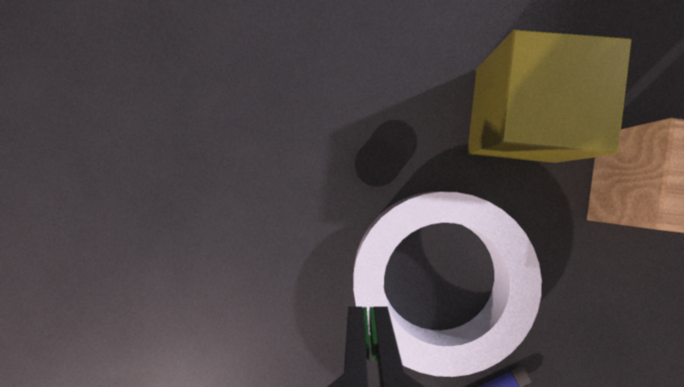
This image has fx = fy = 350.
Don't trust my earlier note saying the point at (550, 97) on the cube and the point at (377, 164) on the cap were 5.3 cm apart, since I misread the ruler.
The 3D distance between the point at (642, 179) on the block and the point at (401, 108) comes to 14 cm.
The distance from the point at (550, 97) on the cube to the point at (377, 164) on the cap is 10.1 cm.
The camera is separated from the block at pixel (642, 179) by 18.7 cm.
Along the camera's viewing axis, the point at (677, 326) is 22.7 cm out.
